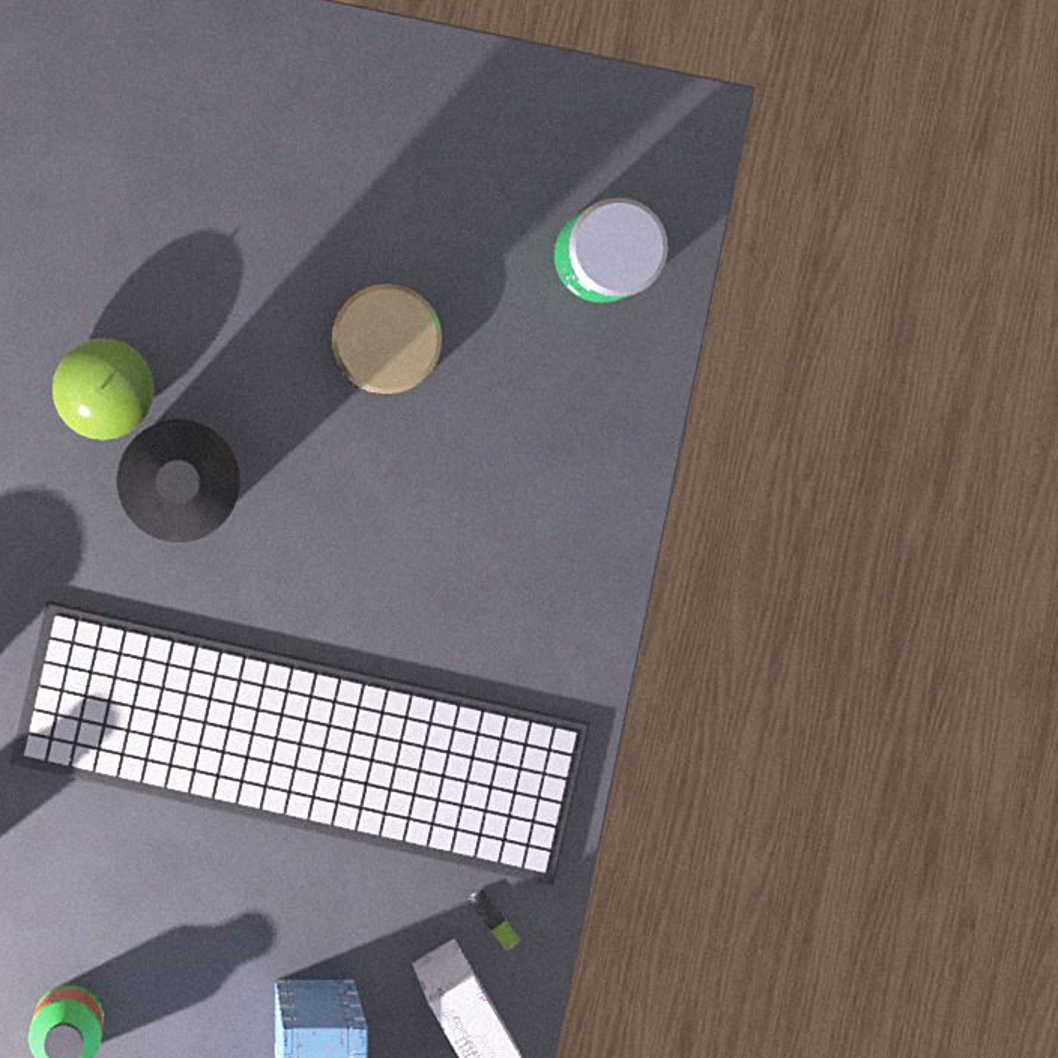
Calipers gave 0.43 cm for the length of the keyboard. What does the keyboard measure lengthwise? I think there's been a mix-up: it looks like 0.43 meters, not 0.43 cm.
